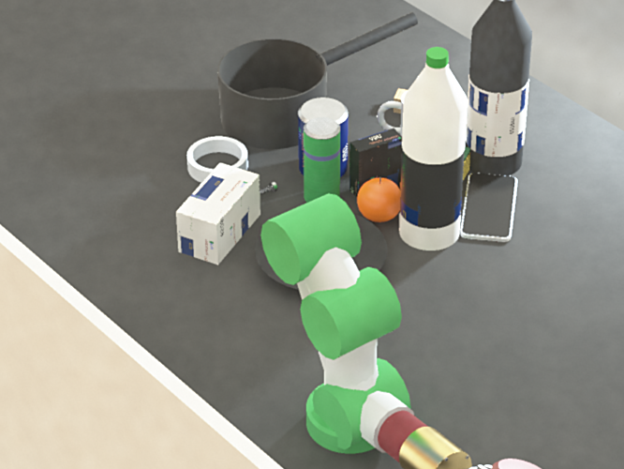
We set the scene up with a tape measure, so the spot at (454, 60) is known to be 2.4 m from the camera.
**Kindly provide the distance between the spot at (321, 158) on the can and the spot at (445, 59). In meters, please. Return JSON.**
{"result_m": 0.2}

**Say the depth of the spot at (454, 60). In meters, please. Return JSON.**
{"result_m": 2.4}

